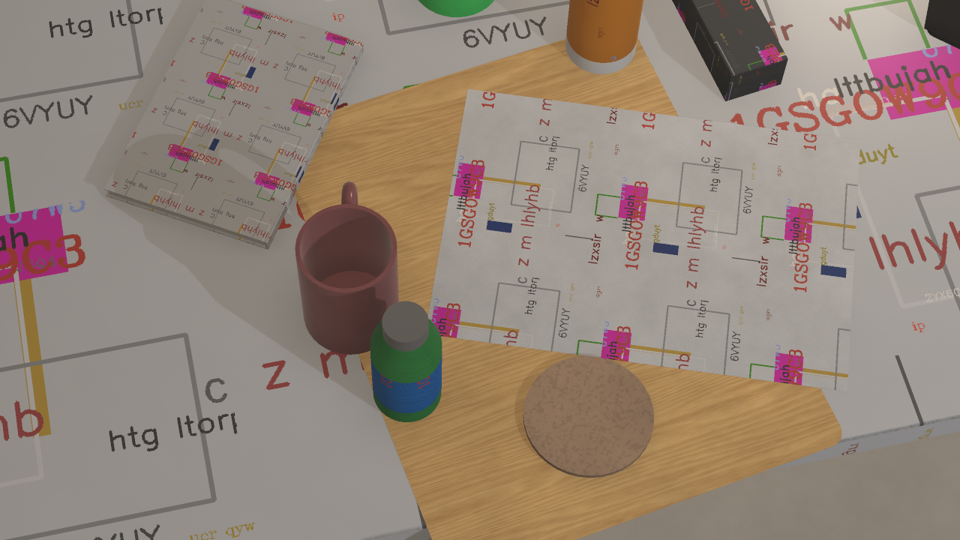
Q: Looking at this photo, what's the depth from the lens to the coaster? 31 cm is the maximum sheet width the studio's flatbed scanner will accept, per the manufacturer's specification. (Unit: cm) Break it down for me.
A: Actual span ≈ 8.9 cm
Edges: (523, 417), (653, 417)
Span in the image = 653 - 523 = 130 px
Focal length ≈ 1890 px
Distance from the camera = focal length * actual span / span in the image = 1890 * 8.9 / 130 = 129.4 cm
